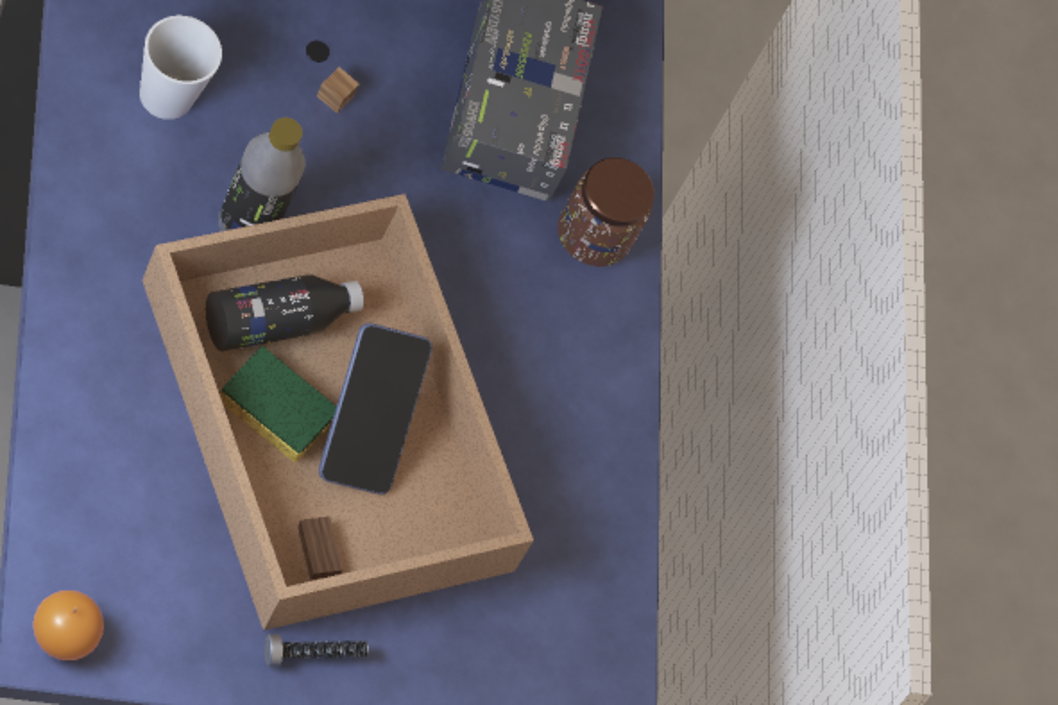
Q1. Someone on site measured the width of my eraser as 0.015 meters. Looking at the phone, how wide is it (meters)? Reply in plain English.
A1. The physical width of the phone comes out to 0.08 metres.

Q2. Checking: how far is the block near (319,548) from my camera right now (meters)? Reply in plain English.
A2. Relative to the camera, the block near (319,548) sits at a depth of 4.53 metres.

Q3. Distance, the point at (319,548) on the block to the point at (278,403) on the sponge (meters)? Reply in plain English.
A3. Measured point to point, the point at (319,548) on the block and the point at (278,403) on the sponge are 0.15 metres apart.

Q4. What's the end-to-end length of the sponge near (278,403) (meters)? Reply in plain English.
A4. Along its longest axis, the sponge near (278,403) measures 0.1 metres.

